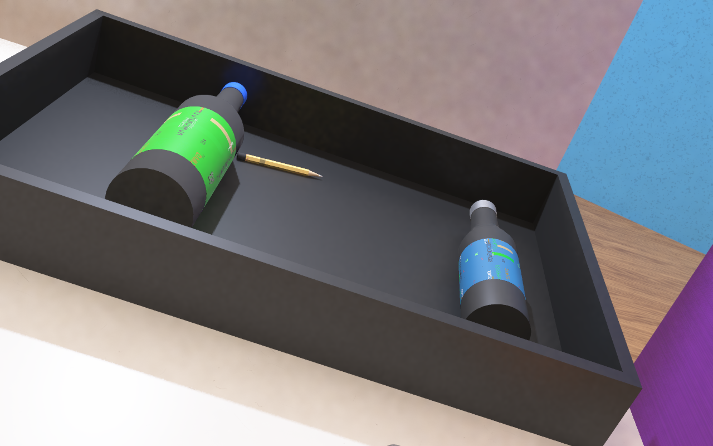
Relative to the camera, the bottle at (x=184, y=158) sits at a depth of 650mm.
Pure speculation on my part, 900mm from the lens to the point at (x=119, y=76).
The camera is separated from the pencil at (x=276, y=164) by 850mm.
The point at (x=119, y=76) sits 915mm from the camera.
